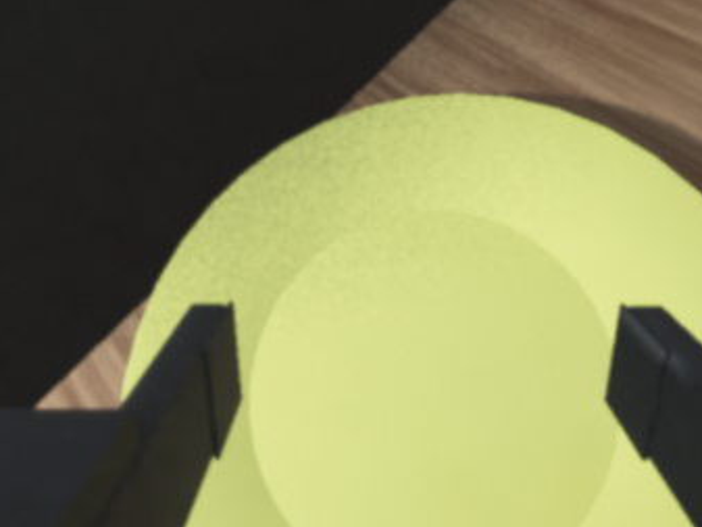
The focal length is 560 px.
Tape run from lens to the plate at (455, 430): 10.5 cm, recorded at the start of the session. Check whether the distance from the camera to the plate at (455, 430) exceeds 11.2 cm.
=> no
